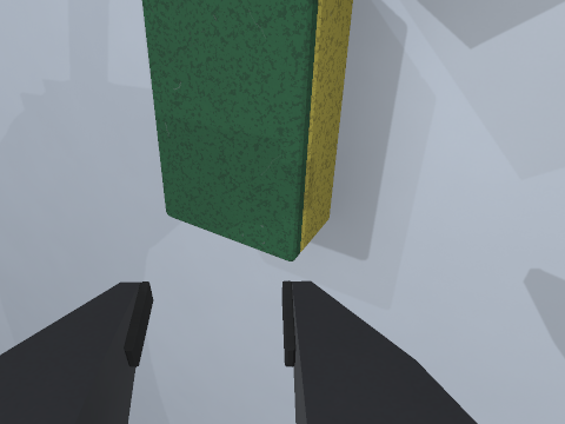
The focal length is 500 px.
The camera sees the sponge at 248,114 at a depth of 175 millimeters.
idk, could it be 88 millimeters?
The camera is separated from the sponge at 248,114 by 175 millimeters.
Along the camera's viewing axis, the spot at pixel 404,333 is 238 millimeters out.
